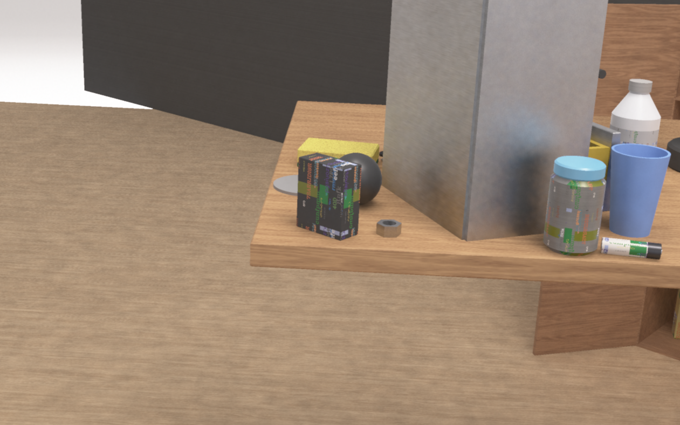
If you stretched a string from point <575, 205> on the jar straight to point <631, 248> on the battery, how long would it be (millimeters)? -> About 86 millimeters
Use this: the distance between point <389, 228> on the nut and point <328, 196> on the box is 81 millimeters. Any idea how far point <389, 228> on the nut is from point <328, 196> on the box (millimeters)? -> 81 millimeters
